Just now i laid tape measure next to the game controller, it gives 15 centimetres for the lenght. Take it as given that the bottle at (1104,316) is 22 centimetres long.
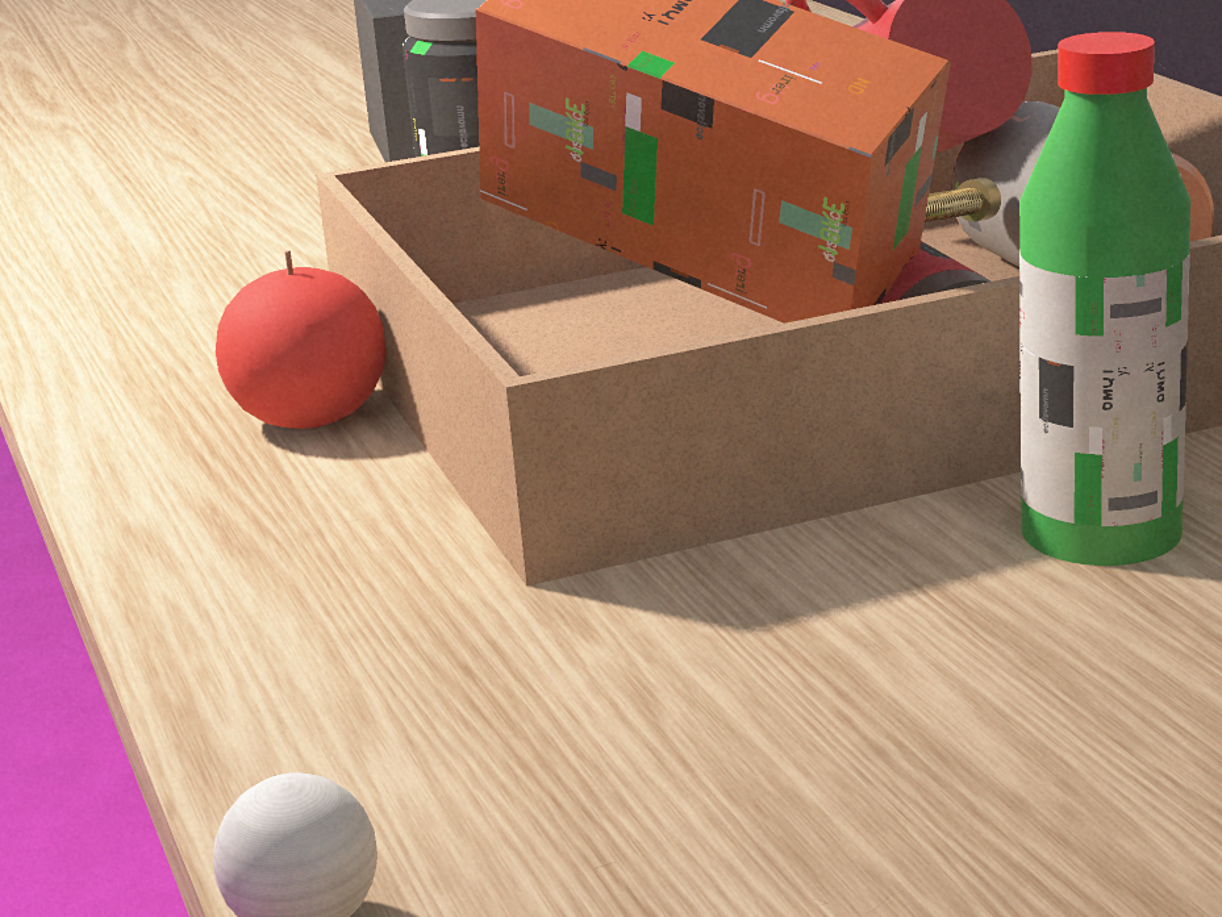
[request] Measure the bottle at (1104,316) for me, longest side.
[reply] That's given as 22 centimetres.
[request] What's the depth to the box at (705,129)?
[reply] The camera is 96.3 centimetres from the box at (705,129).
